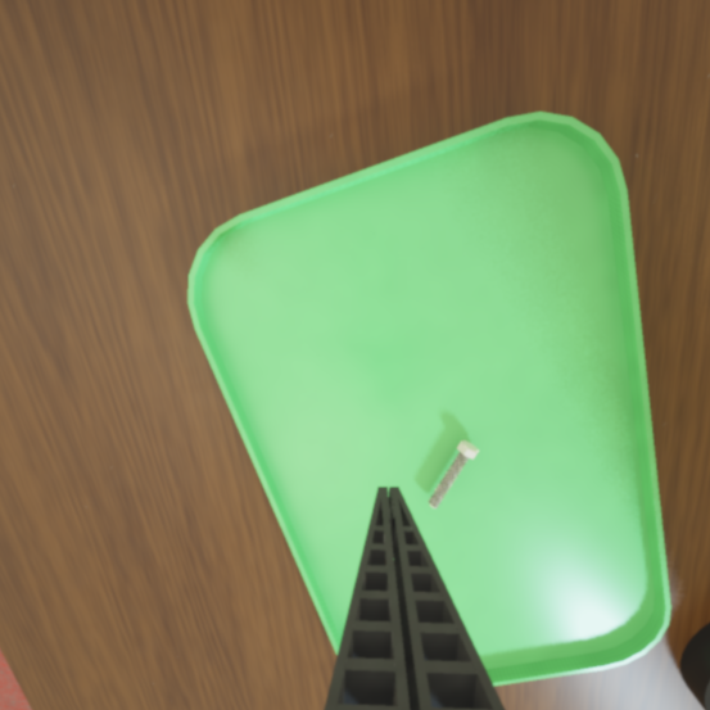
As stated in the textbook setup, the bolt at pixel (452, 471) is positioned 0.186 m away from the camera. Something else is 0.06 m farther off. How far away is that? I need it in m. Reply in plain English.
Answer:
Going by the figure you gave, it's 0.246 m.
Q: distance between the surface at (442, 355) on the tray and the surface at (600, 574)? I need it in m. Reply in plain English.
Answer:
The surface at (442, 355) on the tray and the surface at (600, 574) are 0.174 m apart.
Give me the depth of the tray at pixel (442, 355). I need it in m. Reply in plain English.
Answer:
The distance between the lens and the tray at pixel (442, 355) is 0.177 m.
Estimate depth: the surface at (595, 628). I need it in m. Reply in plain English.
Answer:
The range from the camera to the surface at (595, 628) is 0.218 m.
